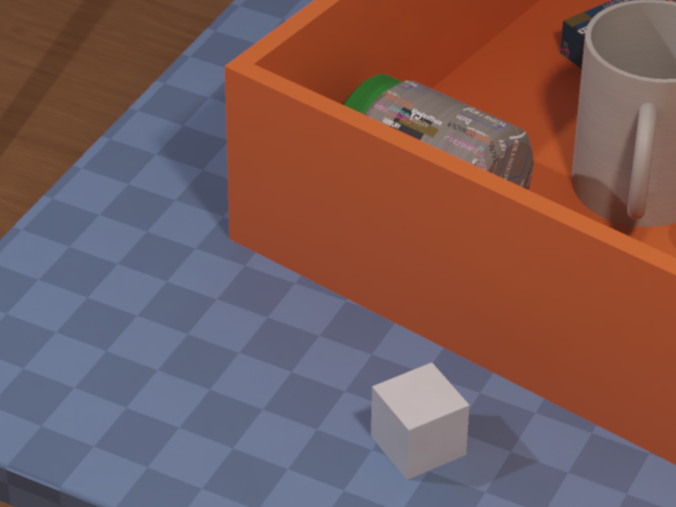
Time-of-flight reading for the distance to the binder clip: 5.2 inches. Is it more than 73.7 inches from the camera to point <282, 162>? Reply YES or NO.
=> NO
